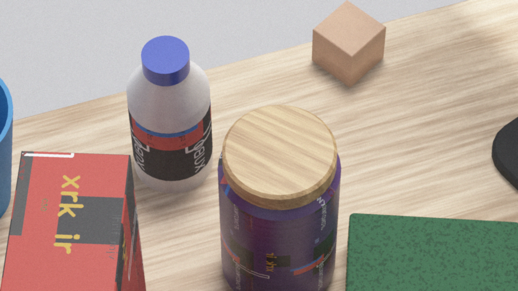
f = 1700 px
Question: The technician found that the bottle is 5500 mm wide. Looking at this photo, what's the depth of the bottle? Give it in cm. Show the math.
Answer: 5500 mm can't be right, so I'll go by the picture.
Real size ≈ 5.2 cm
Edges: (129, 118), (210, 110)
Size in the image = √((210 - 129)² + (118 - 110)²) = 81 px
Distance = focal length · real size / size in the image = 1700 · 5.2 / 81 = 109.1 cm
